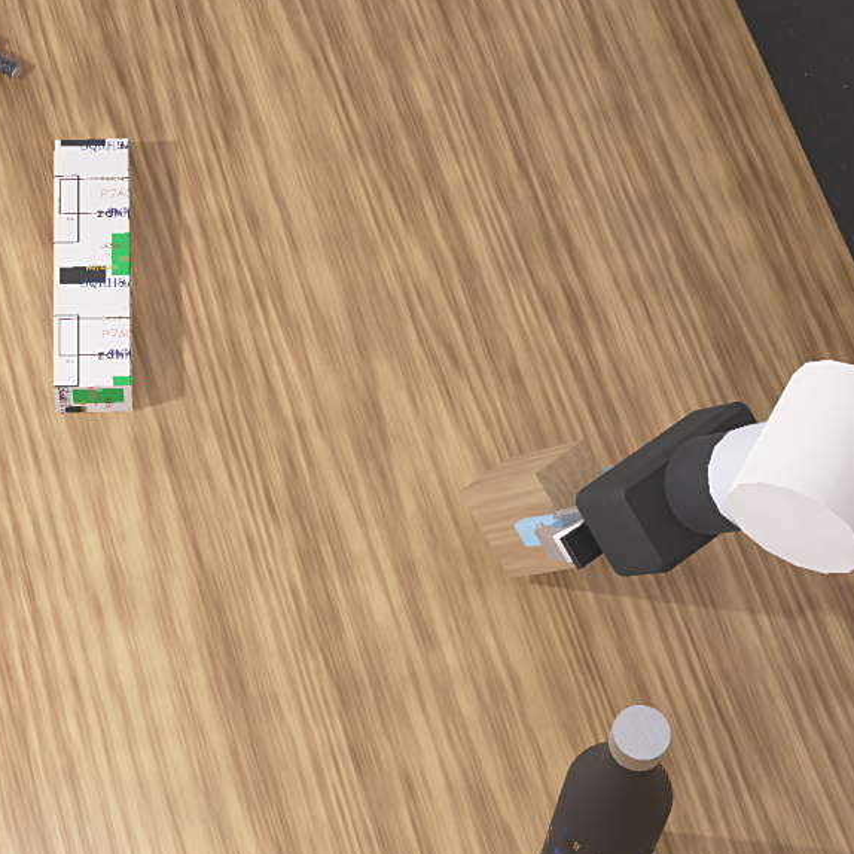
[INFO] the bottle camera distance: 1.4 m
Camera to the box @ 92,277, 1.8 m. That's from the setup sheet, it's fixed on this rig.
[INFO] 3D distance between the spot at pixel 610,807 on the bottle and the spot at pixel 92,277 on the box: 0.5 m
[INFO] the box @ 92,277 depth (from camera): 1.8 m
